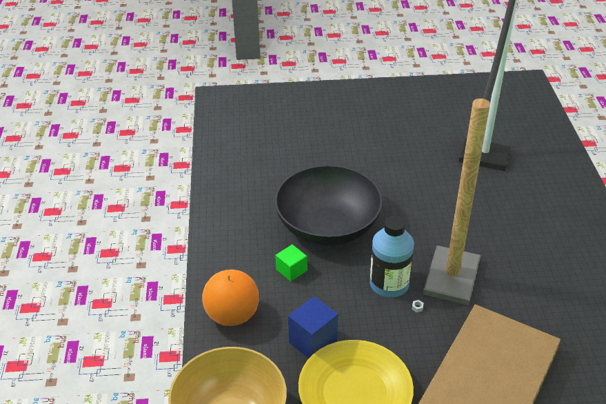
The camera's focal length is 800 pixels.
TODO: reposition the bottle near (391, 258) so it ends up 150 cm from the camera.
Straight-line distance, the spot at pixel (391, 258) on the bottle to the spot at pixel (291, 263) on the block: 16.2 cm.
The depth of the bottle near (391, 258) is 117 cm.
